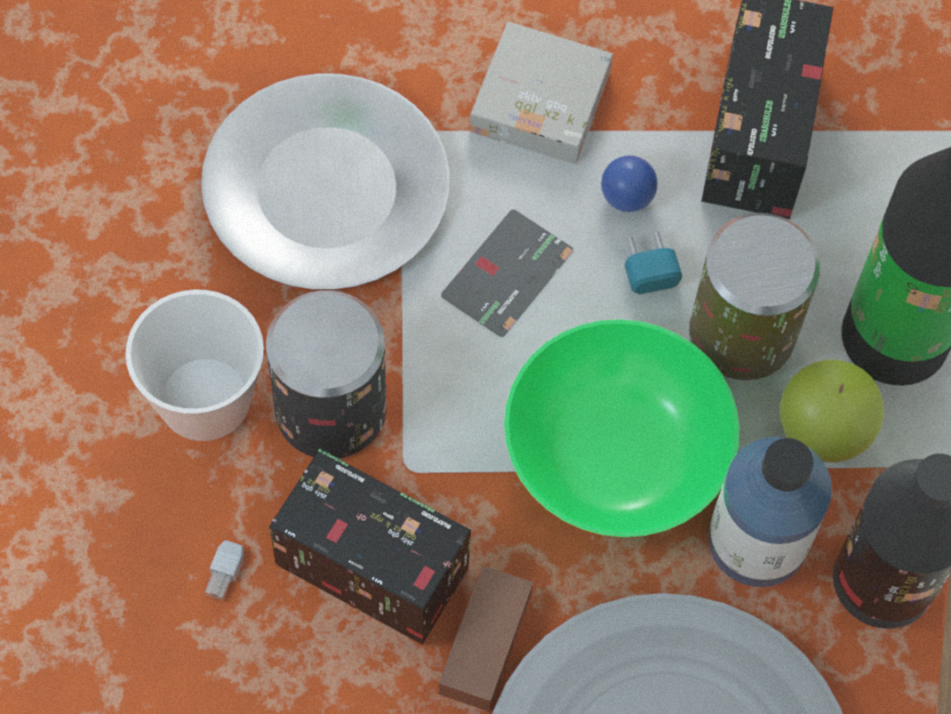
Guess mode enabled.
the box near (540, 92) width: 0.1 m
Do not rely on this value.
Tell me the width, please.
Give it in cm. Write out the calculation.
Distance ≈ 159.3 cm
Endpoints: (486, 75), (595, 109)
Size in pixels = √((595 − 486)² + (109 − 75)²) = 114 px
Focal length ≈ 2250 px
Real size = distance × size in pixels / focal length = 159.3 × 114 / 2250 = 8.1 cm
